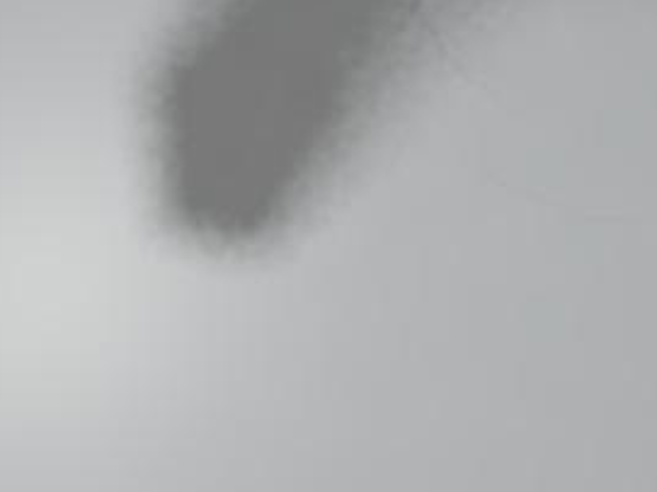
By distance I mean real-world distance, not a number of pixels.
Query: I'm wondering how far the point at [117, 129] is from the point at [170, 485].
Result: 5.3 cm
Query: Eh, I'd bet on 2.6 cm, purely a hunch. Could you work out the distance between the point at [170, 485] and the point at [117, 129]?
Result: 5.3 cm
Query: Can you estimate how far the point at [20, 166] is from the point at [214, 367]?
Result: 3.6 cm
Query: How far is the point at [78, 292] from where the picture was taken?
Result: 17 cm
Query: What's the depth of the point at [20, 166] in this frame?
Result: 16.3 cm
